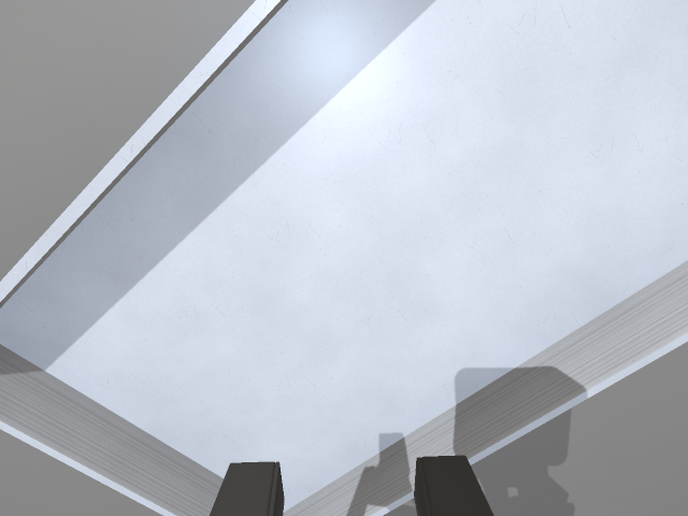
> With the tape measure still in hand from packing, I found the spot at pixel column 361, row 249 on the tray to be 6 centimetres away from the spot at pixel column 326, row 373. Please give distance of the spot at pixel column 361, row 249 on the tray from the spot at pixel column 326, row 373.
From what you told me, 6 centimetres.
